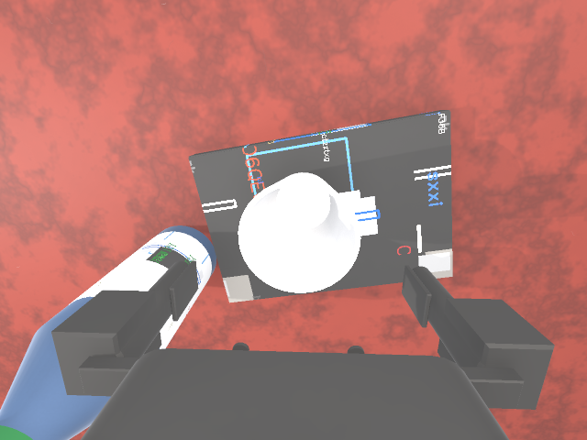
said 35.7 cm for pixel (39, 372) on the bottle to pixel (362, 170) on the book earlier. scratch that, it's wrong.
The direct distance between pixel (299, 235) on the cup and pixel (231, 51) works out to 14.8 cm.
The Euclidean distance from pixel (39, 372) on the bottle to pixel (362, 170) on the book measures 22.1 cm.
